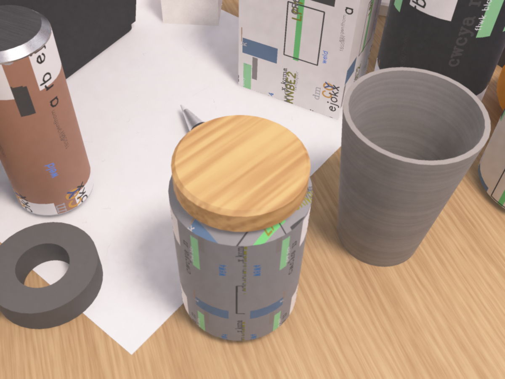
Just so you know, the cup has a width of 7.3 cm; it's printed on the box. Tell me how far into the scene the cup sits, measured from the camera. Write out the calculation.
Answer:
Actual size = 7.3 cm (as stated)
Opposite edges: (341, 127), (449, 198)
Size in the image = √((449 - 341)² + (198 - 127)²) = 129 px
Focal length ≈ 570 px
Distance = focal length × actual size / size in the image = 570 × 7.3 / 129 = 32.3 cm
